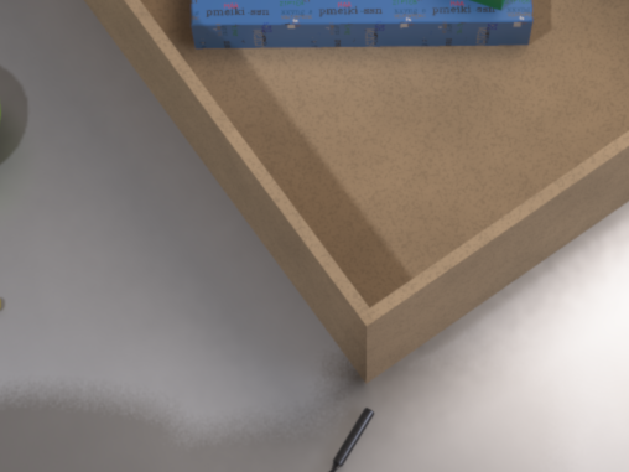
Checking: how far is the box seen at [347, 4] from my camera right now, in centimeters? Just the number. 121.6
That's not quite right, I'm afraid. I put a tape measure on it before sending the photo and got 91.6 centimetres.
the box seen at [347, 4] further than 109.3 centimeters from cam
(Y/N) N
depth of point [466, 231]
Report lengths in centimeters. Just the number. 90.7
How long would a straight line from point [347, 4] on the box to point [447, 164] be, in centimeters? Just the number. 8.7
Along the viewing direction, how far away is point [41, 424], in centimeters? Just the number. 88.5
